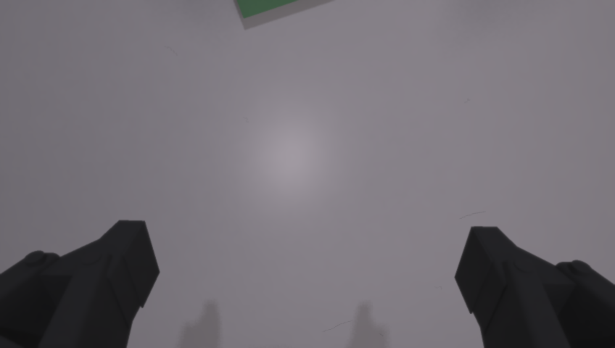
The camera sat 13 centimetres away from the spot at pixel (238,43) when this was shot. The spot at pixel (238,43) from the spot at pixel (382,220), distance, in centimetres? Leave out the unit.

10.3

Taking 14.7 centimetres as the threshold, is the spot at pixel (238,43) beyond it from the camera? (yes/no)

no

